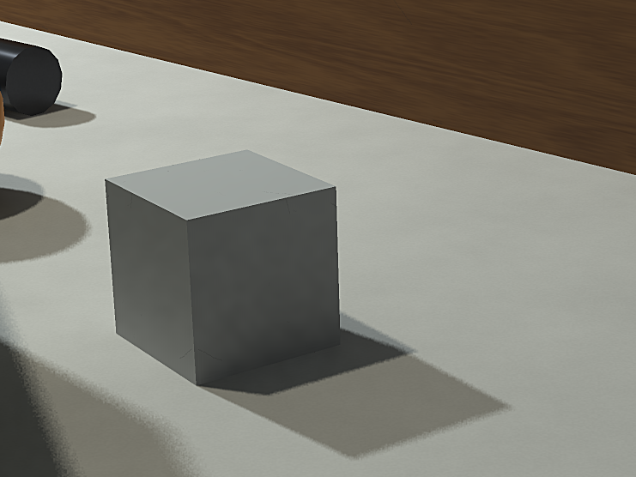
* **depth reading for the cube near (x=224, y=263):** 40.9 cm
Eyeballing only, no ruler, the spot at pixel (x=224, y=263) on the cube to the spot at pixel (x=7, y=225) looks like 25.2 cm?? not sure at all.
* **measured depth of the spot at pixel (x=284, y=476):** 36.7 cm
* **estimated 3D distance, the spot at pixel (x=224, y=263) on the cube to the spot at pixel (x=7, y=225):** 14.6 cm
